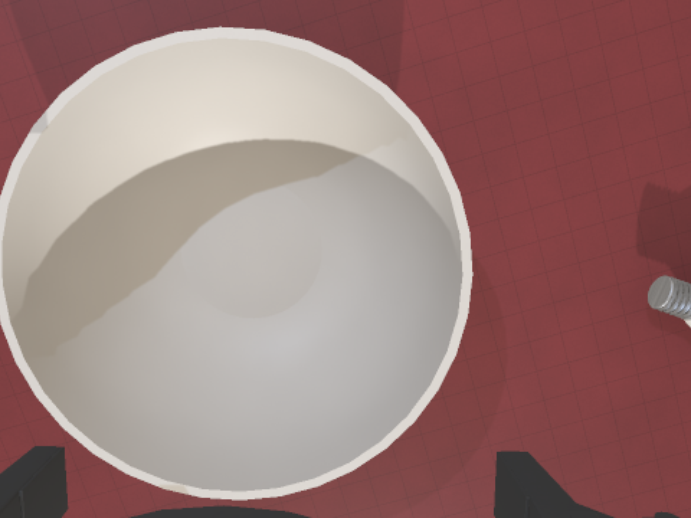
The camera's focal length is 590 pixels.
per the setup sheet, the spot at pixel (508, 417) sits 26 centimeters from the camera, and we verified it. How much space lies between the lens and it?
26 centimeters
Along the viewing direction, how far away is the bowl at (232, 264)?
23.8 centimeters
